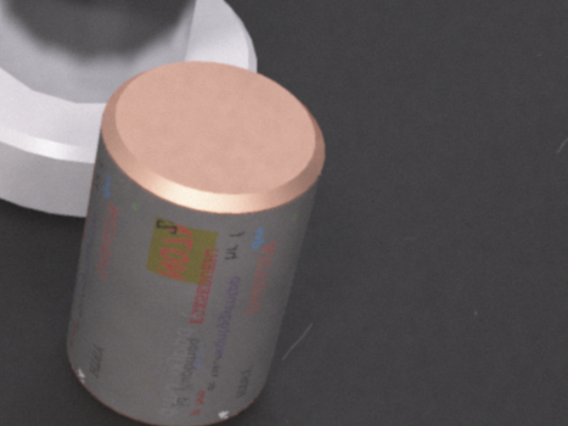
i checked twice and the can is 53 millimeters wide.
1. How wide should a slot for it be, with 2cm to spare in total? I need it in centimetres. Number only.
7.3
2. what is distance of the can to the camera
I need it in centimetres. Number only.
51.4
